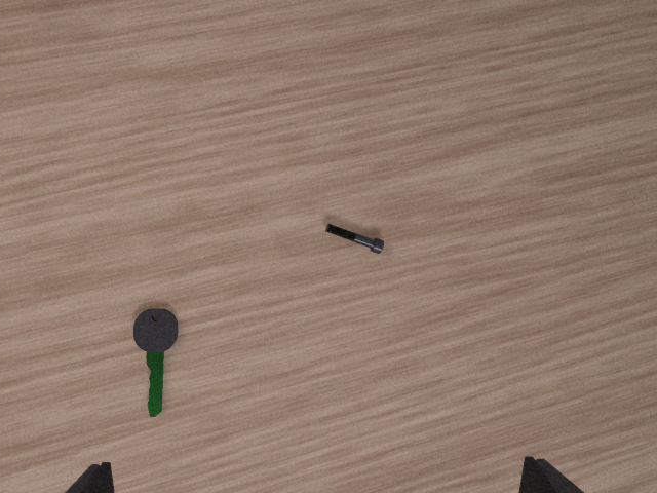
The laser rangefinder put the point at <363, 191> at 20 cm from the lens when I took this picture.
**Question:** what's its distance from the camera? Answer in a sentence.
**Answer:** It's 20 cm, as stated.

